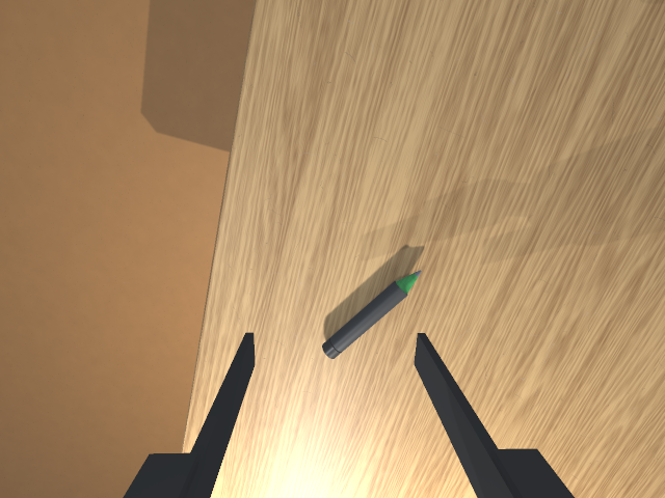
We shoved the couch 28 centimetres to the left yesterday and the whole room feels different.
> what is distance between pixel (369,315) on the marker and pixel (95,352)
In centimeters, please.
164.4 cm
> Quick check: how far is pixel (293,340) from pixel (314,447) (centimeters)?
13.8 cm
